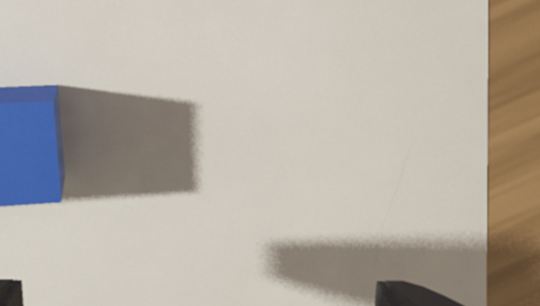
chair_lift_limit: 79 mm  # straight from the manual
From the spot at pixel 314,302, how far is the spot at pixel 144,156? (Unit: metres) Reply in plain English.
roughly 0.08 meters
